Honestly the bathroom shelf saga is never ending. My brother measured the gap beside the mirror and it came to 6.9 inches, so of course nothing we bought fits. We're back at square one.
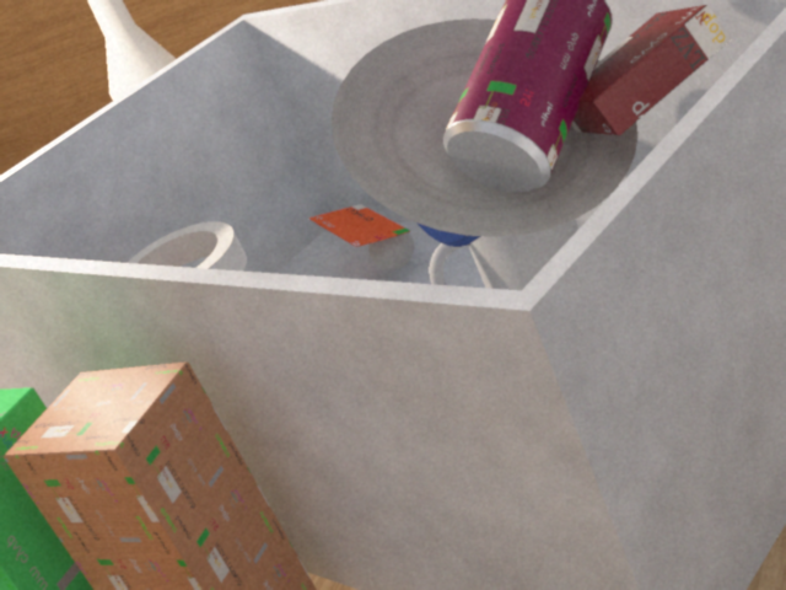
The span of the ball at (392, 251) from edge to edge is 1.4 inches.
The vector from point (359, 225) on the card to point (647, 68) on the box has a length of 15.5 inches.
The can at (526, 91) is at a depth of 26.1 inches.
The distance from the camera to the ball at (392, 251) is 39.4 inches.
